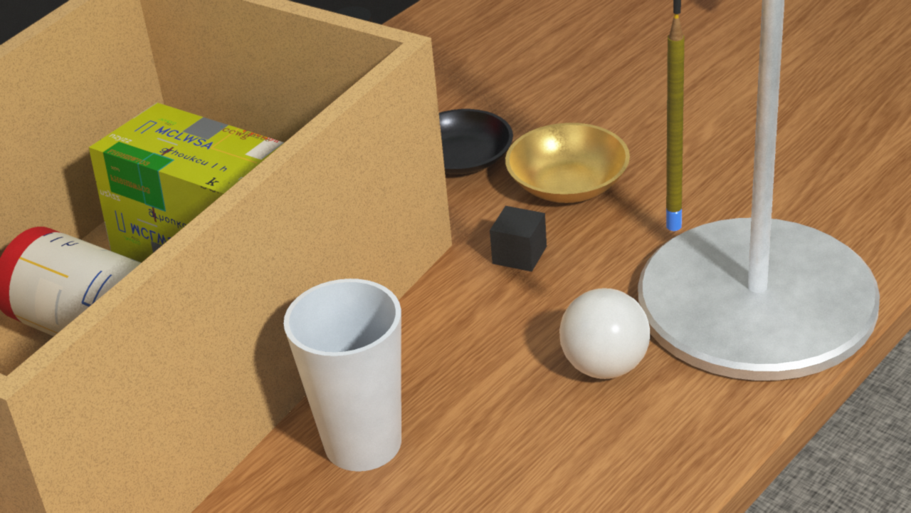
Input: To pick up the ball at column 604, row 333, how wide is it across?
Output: 0.055 m.
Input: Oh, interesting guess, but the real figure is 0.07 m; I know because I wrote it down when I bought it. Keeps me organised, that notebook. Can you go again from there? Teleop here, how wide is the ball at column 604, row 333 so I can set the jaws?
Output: 0.07 m.
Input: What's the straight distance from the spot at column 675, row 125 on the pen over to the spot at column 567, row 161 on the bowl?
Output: 0.412 m.
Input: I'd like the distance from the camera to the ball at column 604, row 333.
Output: 1.192 m.
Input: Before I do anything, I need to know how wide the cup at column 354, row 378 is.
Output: 0.074 m.
